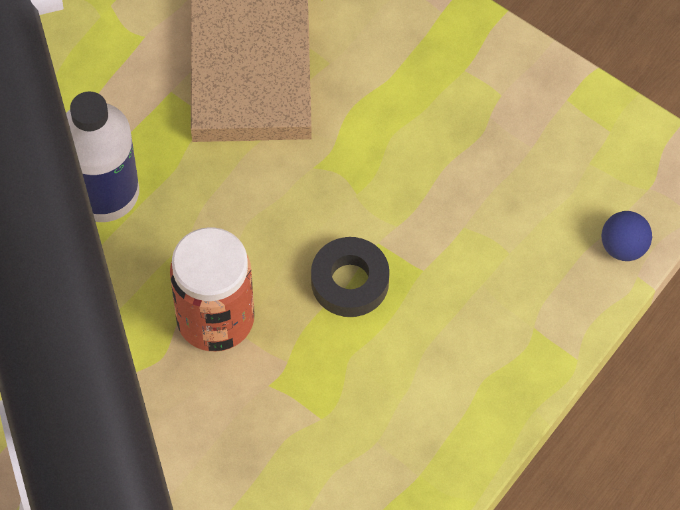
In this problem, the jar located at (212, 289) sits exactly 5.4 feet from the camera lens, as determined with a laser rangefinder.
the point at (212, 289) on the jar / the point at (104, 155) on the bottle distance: 0.4 feet.
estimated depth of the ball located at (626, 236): 5.7 feet.
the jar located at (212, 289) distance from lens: 5.4 feet.
